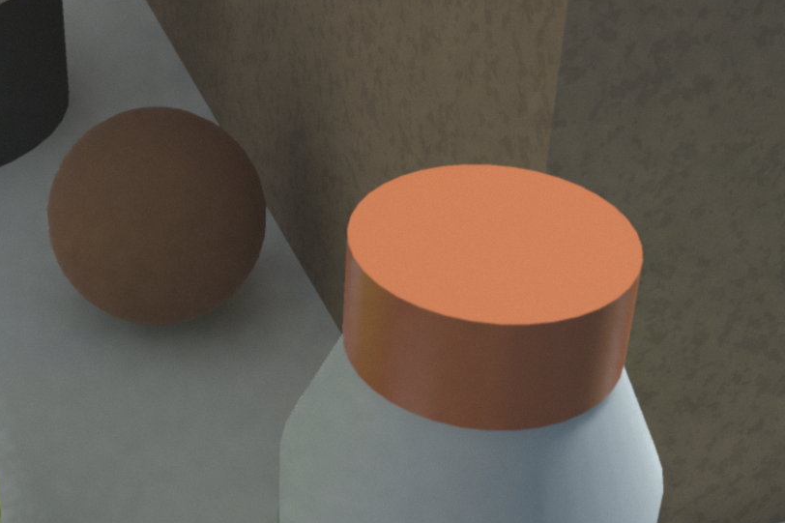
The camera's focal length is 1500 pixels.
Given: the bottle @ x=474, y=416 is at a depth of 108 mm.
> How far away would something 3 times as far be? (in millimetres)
324 mm
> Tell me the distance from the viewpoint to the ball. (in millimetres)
200 mm
